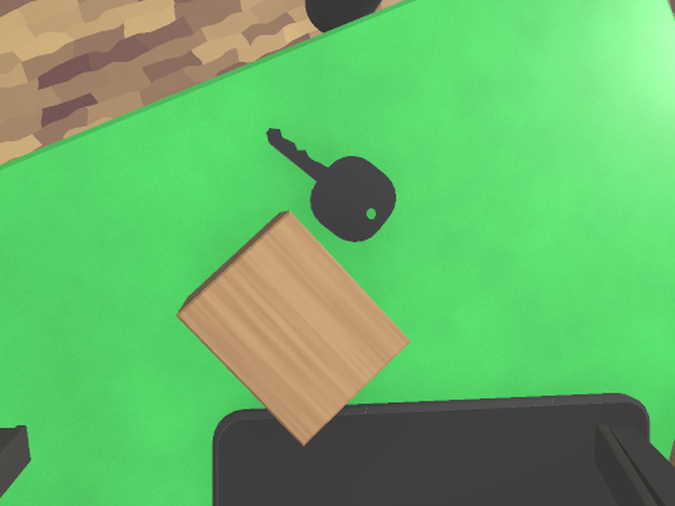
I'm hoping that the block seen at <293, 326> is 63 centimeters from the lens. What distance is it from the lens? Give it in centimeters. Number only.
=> 21.1
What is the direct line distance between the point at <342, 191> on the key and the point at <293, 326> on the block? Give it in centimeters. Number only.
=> 6.5
